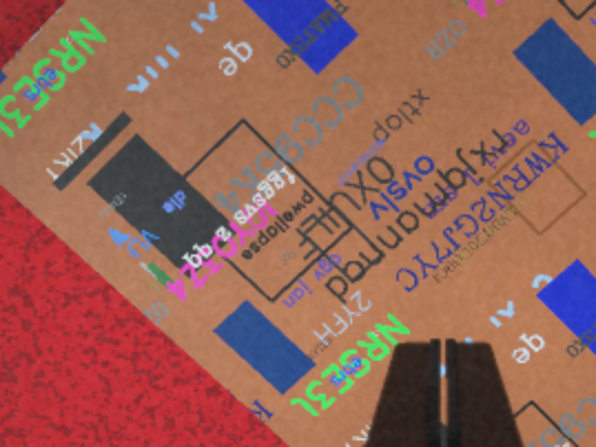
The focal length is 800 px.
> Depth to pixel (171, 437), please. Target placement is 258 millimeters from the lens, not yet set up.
288 millimeters
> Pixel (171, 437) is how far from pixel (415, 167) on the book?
131 millimeters
